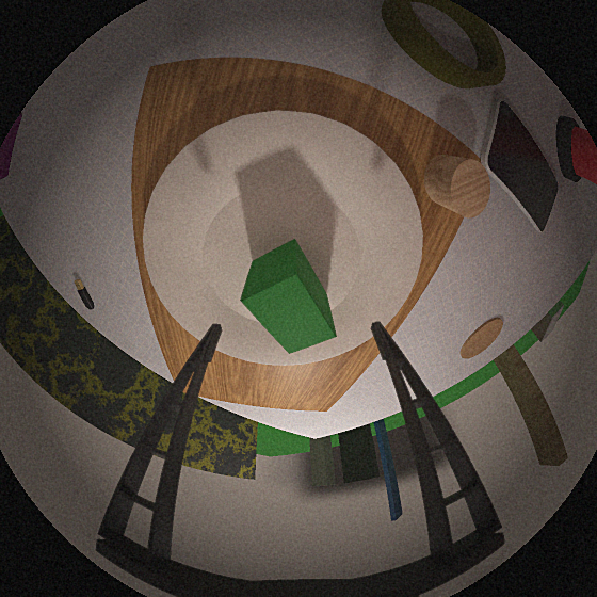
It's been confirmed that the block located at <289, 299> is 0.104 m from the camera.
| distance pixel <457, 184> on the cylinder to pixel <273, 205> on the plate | 0.112 m |
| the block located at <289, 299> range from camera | 0.104 m |
